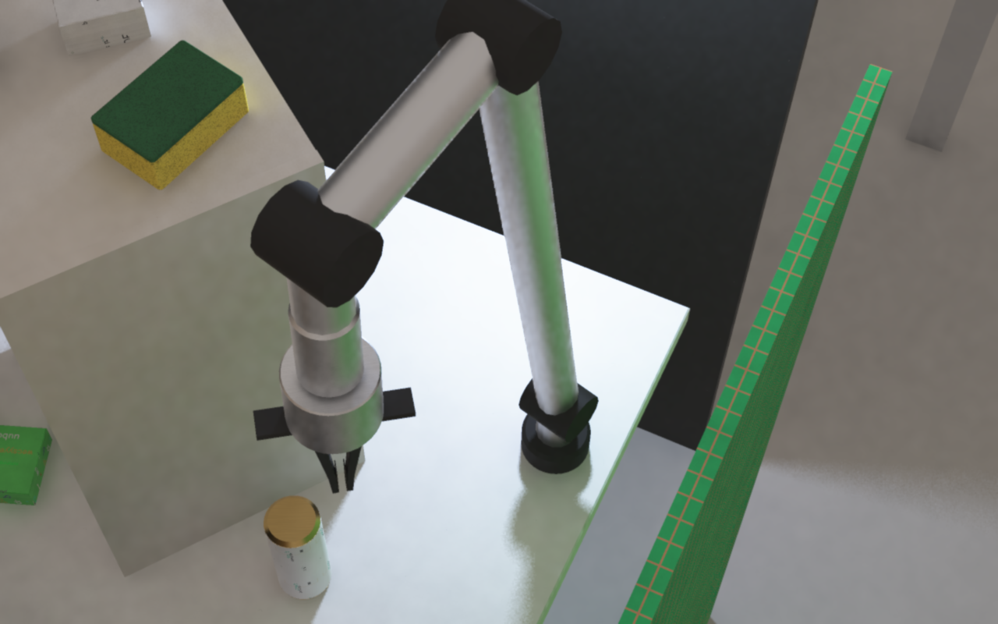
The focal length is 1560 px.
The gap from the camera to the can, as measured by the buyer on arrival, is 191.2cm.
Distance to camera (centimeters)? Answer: 191.2cm.
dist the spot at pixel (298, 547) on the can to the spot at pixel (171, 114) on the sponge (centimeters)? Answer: 60.5cm.
